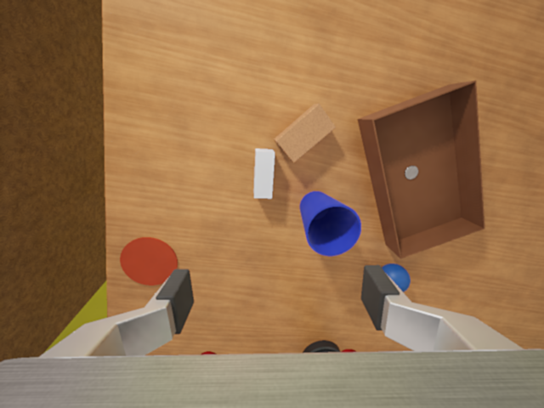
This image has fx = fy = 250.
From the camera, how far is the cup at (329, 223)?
Looks like 43 cm.

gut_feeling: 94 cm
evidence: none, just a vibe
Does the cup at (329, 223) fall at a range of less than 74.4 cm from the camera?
yes

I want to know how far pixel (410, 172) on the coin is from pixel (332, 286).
Around 26.6 cm, point to point.

